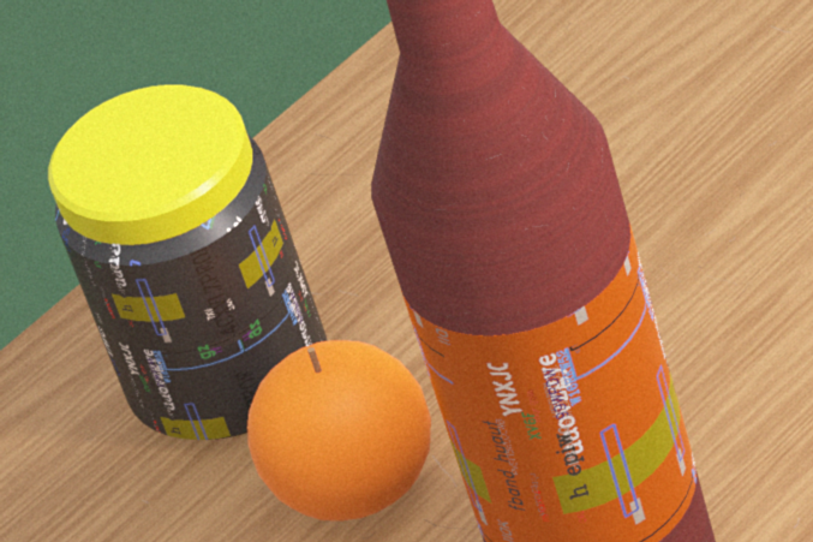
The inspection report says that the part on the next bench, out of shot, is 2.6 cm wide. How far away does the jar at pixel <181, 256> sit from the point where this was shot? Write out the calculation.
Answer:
True size ≈ 7.6 cm
Opposite edges: (87, 302), (286, 222)
Size in pixels = sqrt((286 - 87)^2 + (302 - 222)^2) = 214 px
Focal length ≈ 4170 px
Depth = focal length * true size / size in pixels = 4170 * 7.6 / 214 = 148.1 cm
